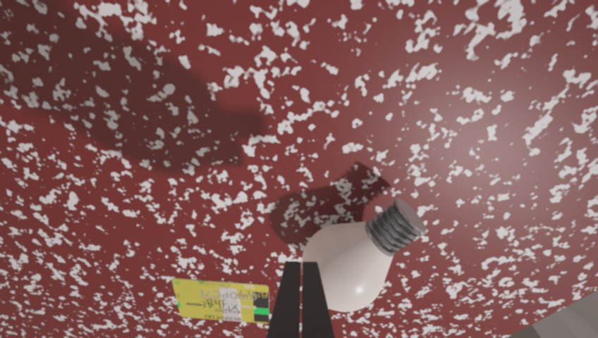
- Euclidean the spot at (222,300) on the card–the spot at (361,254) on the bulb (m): 0.157
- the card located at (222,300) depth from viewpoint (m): 0.26
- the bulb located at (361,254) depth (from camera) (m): 0.167
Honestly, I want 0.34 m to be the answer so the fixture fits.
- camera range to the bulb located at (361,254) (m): 0.167
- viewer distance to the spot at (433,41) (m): 0.15
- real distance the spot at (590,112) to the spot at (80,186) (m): 0.334
